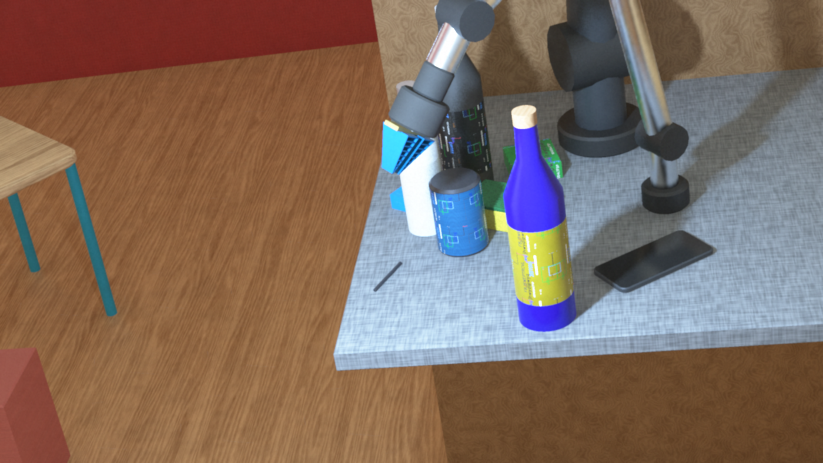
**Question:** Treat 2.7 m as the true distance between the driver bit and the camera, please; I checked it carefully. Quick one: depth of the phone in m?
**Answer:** 2.6 m.

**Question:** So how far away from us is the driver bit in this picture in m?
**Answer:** 2.7 m.

